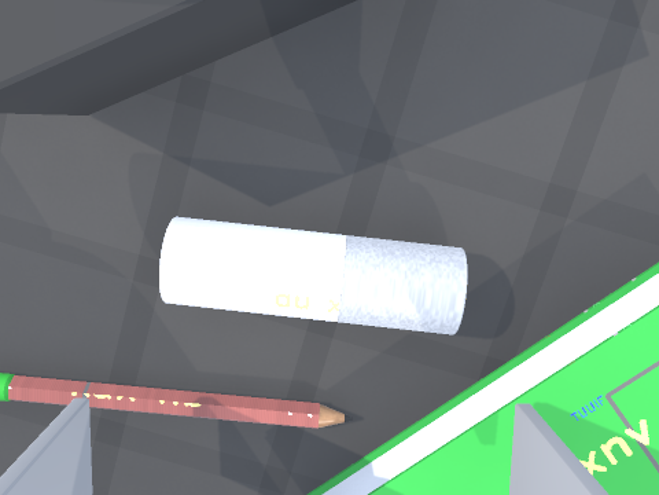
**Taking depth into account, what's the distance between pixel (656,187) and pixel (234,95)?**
10.7 centimeters

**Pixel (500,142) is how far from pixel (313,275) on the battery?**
5.8 centimeters

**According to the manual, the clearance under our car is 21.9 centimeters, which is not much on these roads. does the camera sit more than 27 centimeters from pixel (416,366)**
no

